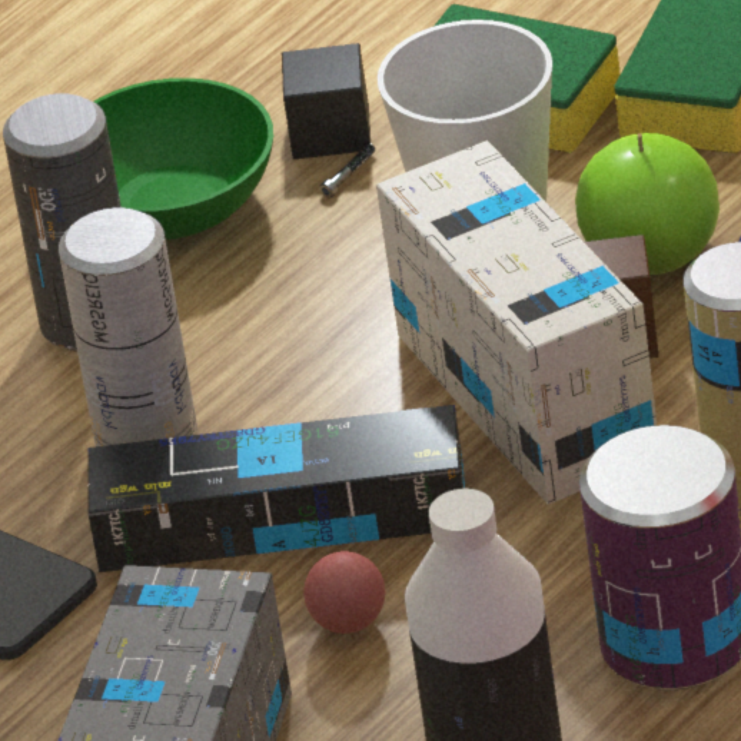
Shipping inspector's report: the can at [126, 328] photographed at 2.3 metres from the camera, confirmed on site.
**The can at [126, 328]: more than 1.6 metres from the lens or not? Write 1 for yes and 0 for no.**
1

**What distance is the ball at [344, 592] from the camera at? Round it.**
2.2 metres

